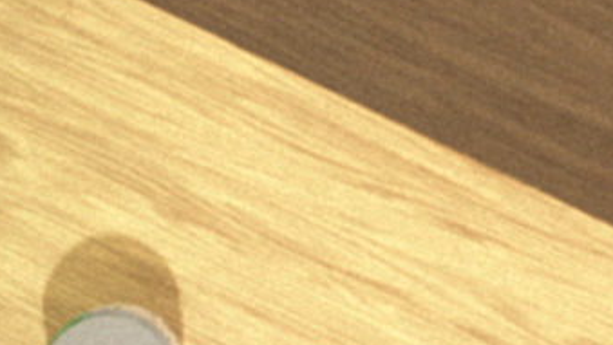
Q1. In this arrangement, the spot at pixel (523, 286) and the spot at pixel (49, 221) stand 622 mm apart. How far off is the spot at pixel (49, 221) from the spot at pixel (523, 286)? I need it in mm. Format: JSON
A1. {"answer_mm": 622}

